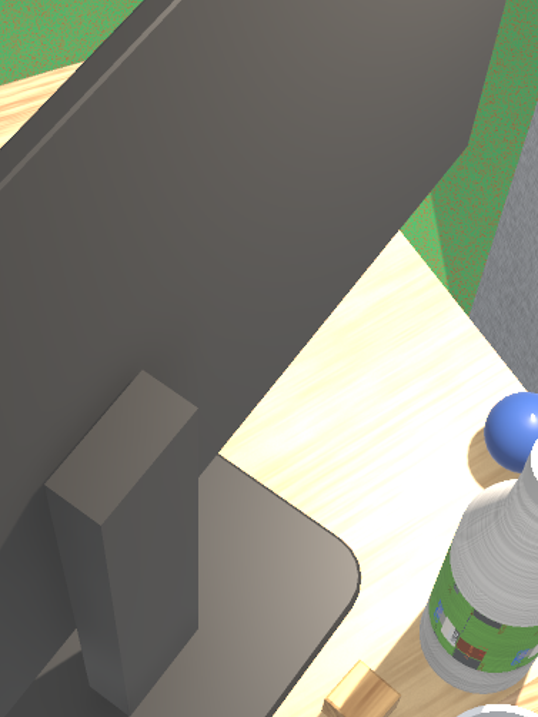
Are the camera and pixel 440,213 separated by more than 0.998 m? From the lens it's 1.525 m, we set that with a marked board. Yes
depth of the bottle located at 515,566 0.613 m
